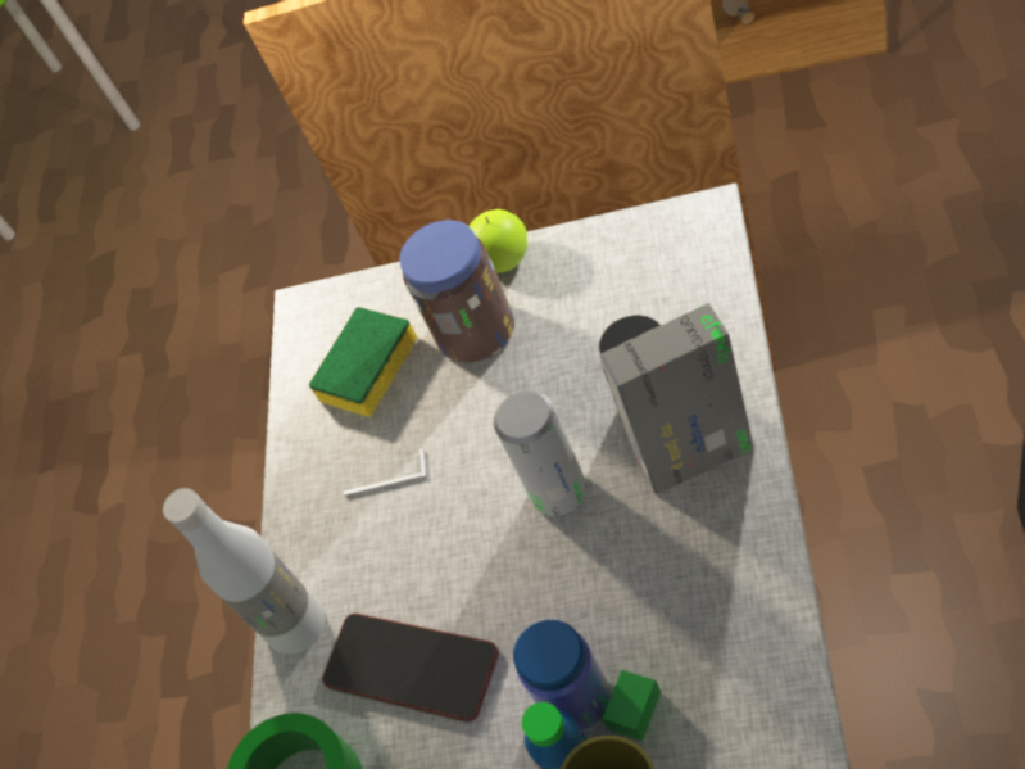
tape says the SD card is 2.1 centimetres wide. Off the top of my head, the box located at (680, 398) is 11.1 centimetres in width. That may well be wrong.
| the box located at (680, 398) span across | 10 centimetres |
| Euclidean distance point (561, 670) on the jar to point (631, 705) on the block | 8.4 centimetres |
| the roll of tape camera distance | 113.8 centimetres |
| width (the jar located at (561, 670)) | 5.7 centimetres |
